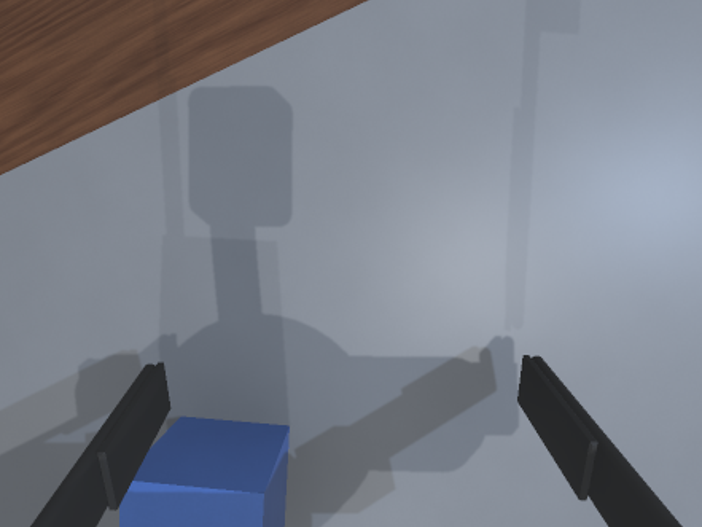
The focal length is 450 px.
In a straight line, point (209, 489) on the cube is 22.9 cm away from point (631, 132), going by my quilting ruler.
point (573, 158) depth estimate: 20.3 cm
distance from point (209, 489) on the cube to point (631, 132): 22.9 cm
